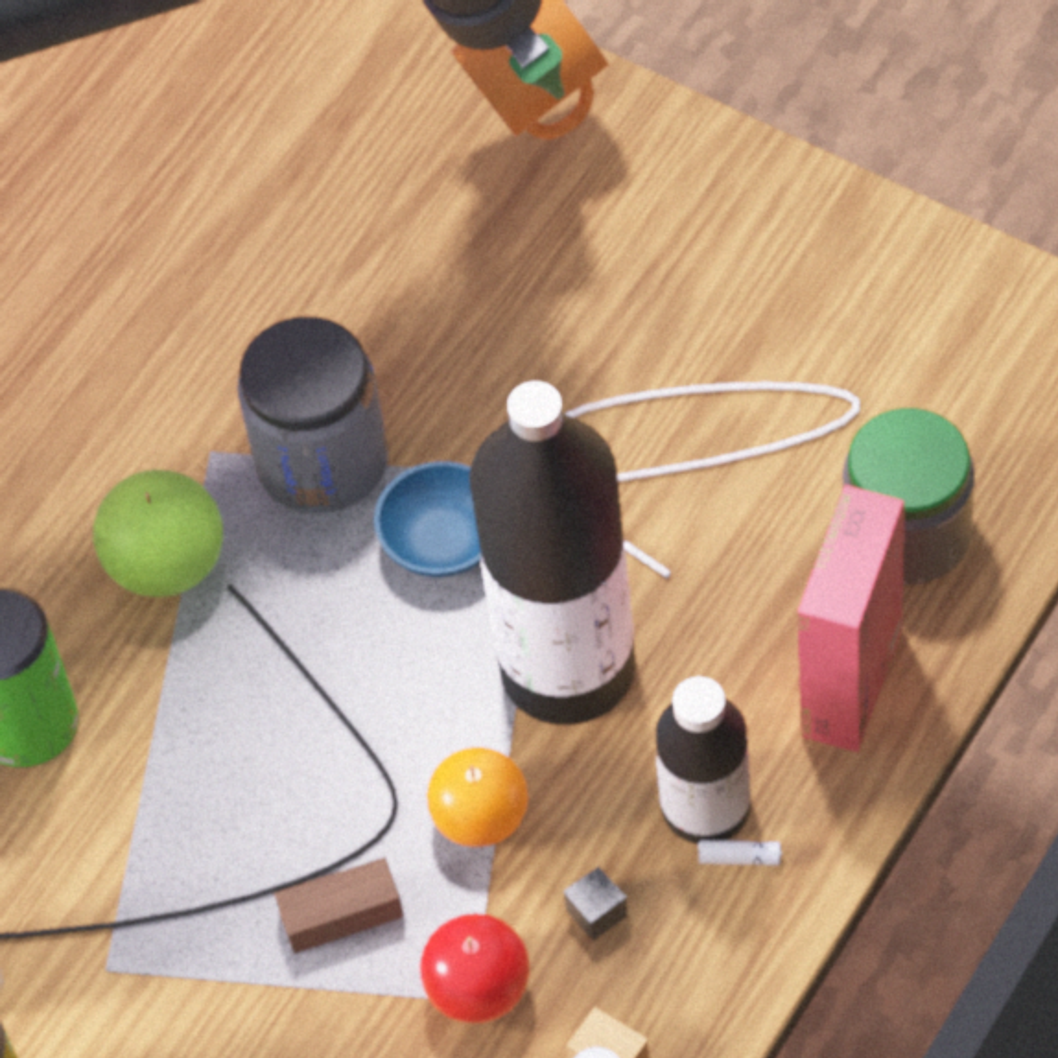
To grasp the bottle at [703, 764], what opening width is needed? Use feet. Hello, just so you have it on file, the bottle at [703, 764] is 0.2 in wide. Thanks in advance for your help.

I think there's been a mix-up: it looks like 0.2 feet, not 0.2 in.

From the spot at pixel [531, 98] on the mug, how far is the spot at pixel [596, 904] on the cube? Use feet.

Around 1.9 feet.

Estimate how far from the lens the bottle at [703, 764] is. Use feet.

It's roughly 8.2 feet from the lens.

